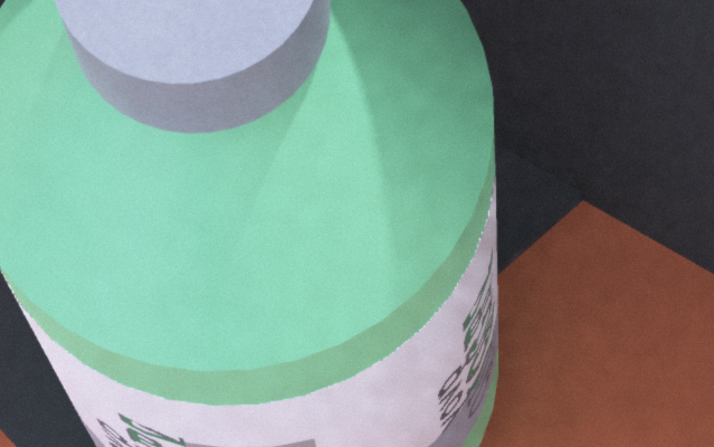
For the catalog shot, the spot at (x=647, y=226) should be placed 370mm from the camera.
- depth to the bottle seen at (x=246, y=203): 286mm
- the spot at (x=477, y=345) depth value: 348mm
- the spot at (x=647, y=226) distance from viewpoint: 402mm
